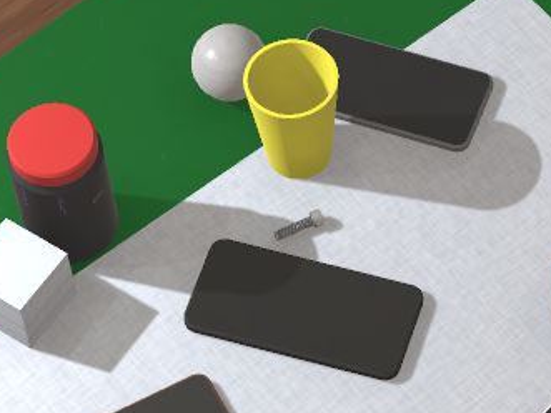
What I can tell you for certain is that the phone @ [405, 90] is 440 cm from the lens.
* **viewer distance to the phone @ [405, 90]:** 440 cm
